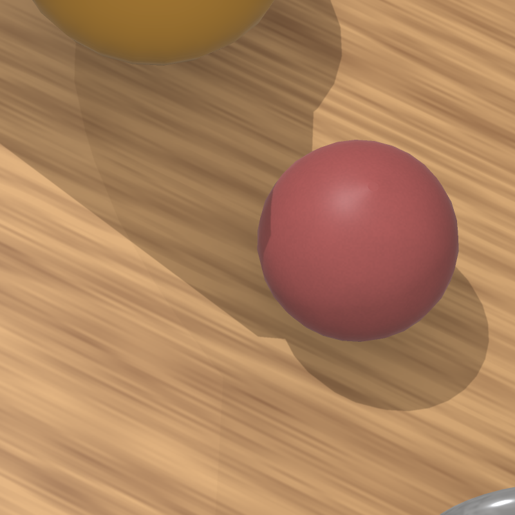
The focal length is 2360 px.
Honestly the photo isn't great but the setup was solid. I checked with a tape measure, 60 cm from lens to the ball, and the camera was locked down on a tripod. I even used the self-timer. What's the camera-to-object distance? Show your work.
Distance = 60.0 cm (your figure)
So the depth is 60.0 cm.
